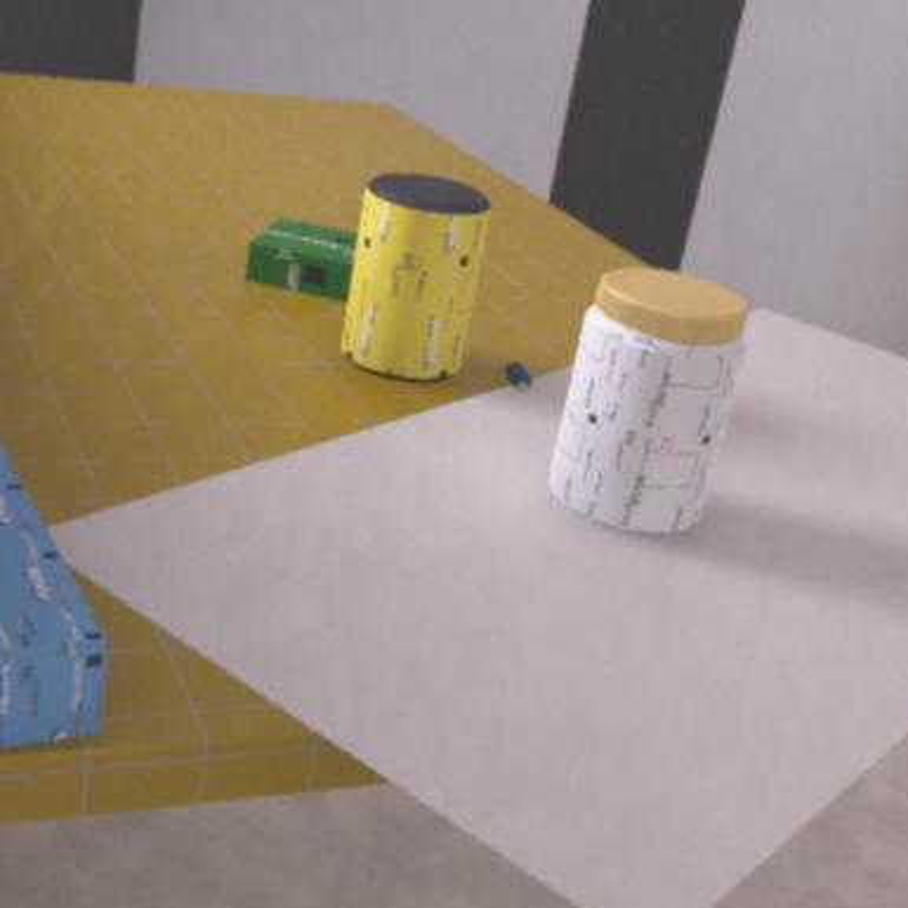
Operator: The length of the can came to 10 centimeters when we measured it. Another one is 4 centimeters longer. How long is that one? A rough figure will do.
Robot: 14 centimeters
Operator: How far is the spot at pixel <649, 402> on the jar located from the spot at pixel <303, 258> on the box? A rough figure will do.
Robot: 30 centimeters
